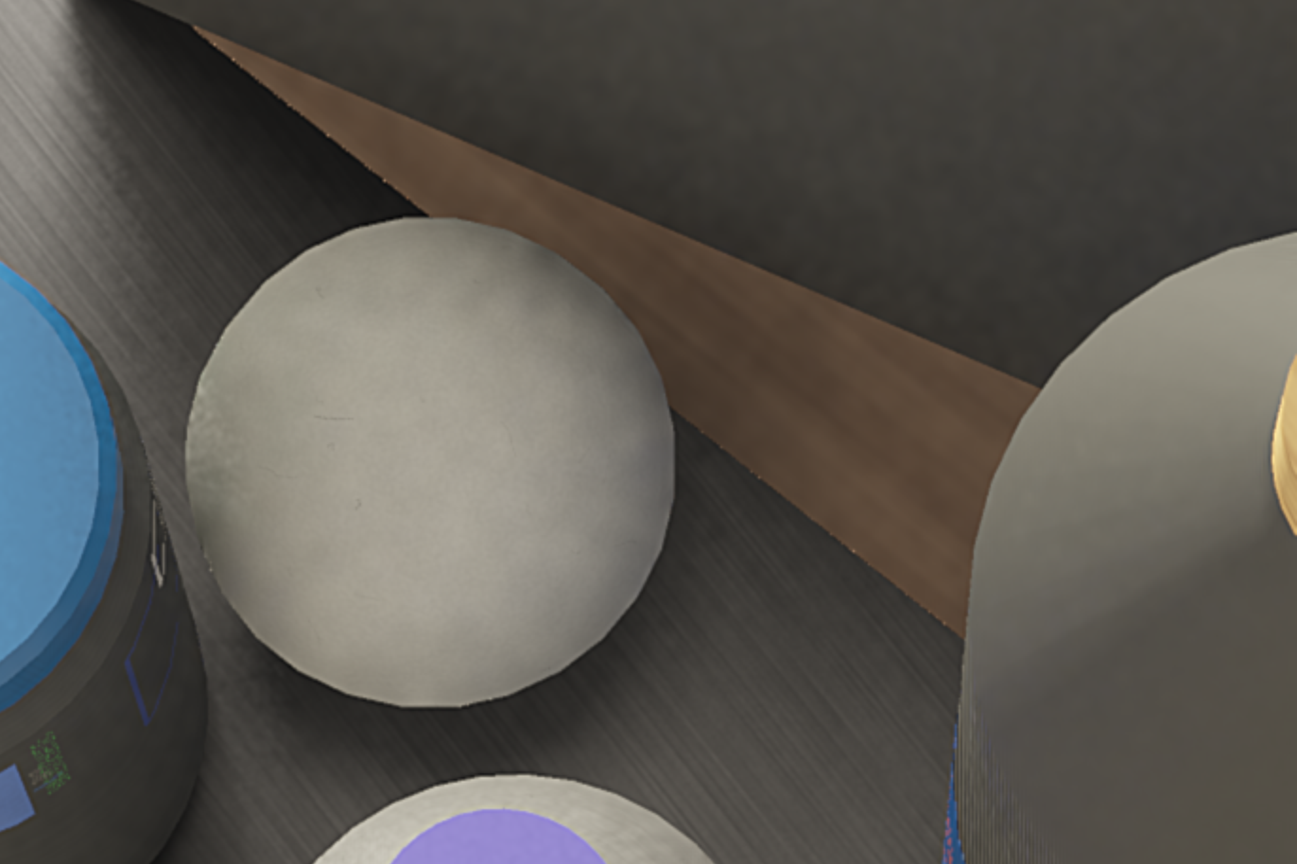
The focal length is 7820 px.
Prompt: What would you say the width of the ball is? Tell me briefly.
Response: 0.065 metres, roughly.

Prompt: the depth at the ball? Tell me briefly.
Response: Approximately 1.031 metres.

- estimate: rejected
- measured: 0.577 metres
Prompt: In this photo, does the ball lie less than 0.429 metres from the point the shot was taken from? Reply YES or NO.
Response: NO.

